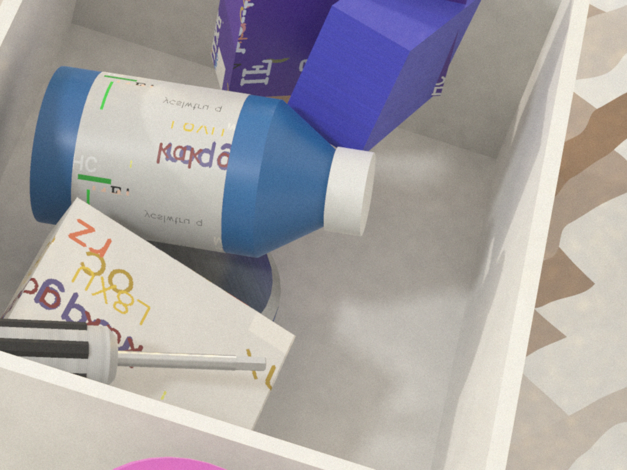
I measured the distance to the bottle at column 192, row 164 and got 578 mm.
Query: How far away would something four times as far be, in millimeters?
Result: 2312 mm
